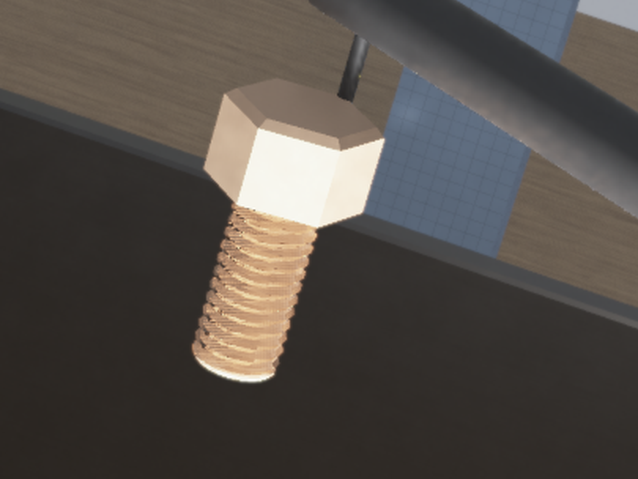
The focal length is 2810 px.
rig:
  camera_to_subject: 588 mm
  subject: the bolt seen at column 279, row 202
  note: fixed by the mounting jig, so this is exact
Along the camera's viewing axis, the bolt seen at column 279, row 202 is 588 mm out.
